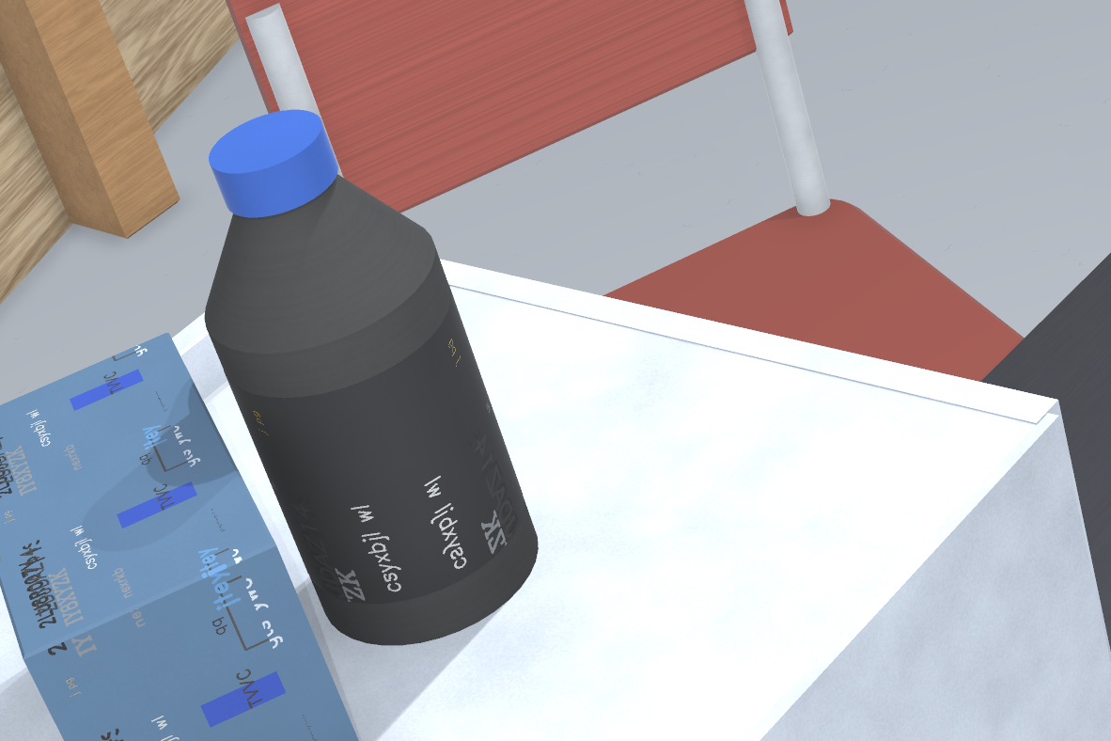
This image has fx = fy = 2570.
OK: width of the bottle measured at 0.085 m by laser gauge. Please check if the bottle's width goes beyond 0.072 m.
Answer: Yes
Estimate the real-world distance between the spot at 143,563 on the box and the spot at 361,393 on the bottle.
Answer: Straight line: 0.101 m.
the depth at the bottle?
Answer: 0.896 m from the camera.
